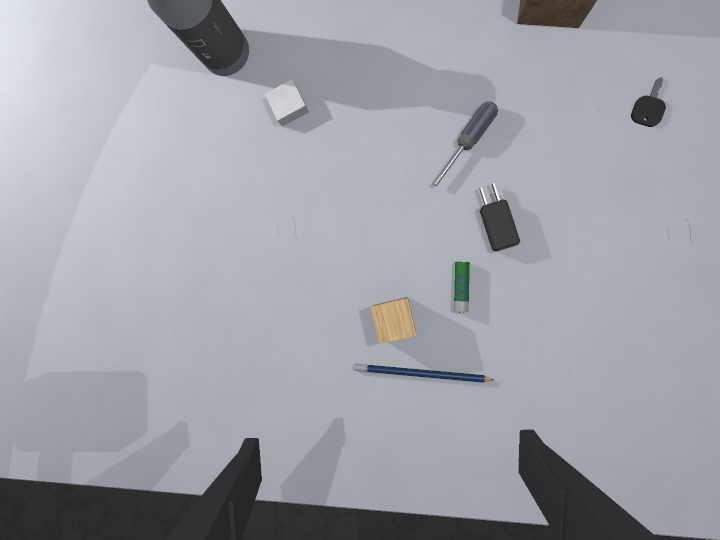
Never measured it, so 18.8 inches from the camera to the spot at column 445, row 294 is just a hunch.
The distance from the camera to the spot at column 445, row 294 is 17 inches.
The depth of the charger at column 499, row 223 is 16.1 inches.
